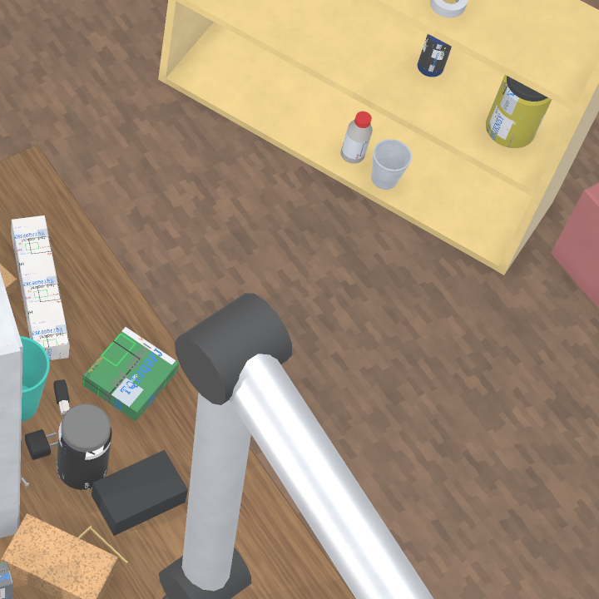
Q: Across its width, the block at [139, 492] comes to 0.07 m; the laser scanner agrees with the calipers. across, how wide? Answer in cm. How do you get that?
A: True size = 7.0 cm (given)
There's nothing to calculate: the width is 7.0 cm.
